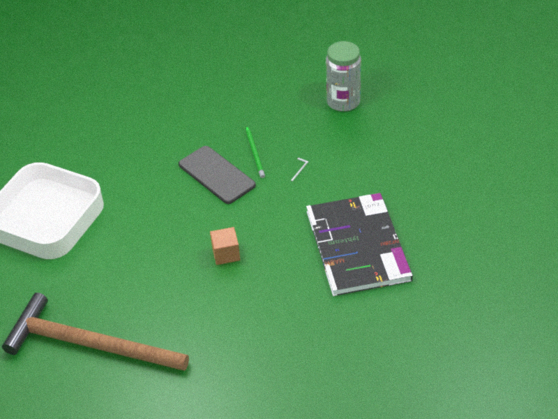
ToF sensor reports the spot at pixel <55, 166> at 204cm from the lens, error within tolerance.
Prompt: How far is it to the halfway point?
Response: 102cm.

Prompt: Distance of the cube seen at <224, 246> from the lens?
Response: Roughly 187cm.

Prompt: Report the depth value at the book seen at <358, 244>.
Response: Roughly 190cm.

